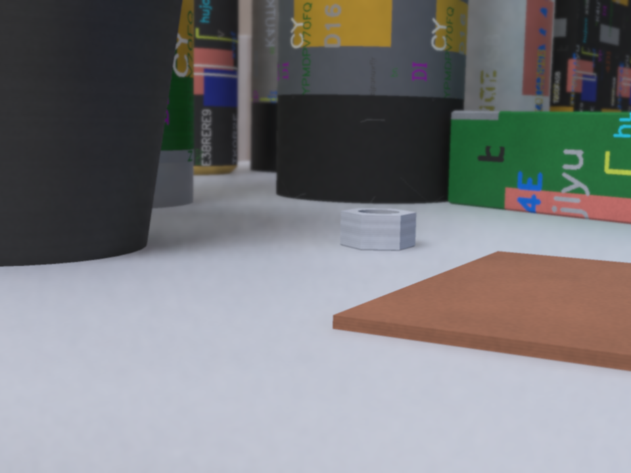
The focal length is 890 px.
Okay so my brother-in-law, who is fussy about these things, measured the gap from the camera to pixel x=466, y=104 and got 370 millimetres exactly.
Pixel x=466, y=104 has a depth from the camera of 370 millimetres.
